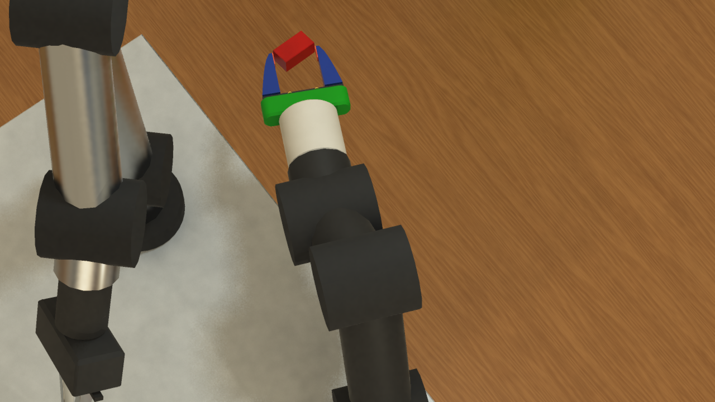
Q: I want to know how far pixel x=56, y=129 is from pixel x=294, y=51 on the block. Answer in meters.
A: 0.5 metres
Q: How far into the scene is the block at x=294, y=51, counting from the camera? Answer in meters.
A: 2.3 metres
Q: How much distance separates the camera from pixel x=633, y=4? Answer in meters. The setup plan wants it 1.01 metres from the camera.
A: 3.53 metres
